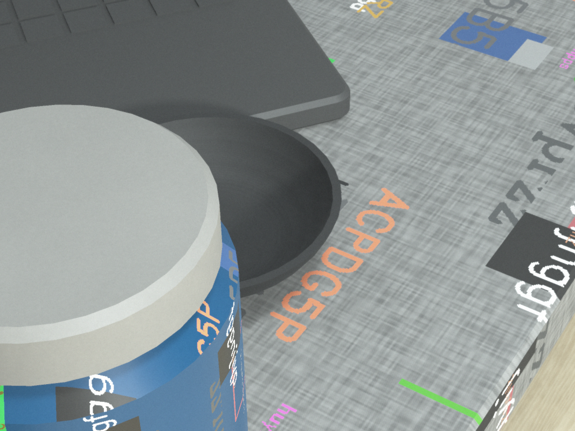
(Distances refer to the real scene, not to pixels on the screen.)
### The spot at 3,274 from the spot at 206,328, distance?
approx 0.04 metres

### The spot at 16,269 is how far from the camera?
Close to 0.212 metres.

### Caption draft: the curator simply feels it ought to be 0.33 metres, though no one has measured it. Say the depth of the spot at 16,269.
Approximately 0.212 metres.

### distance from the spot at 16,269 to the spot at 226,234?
About 0.05 metres.

